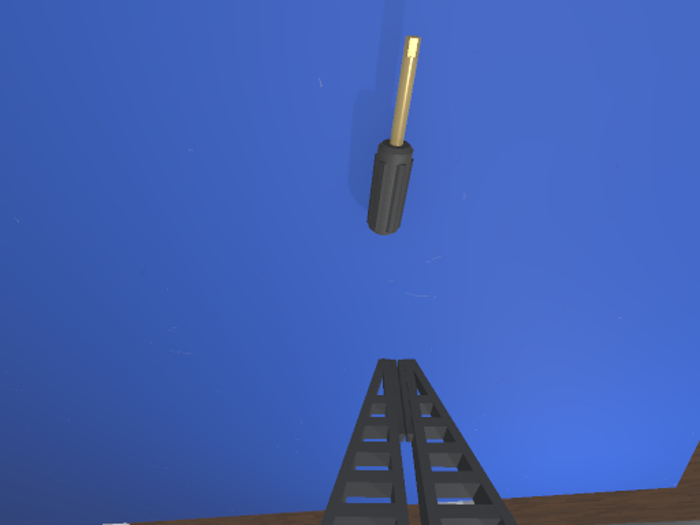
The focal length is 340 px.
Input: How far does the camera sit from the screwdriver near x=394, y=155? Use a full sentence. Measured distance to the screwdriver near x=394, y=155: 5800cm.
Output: Roughly 23.4cm. The 5800cm figure must have the wrong number or unit.
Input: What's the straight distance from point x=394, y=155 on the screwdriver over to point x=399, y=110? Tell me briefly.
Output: Close to 2.8cm.
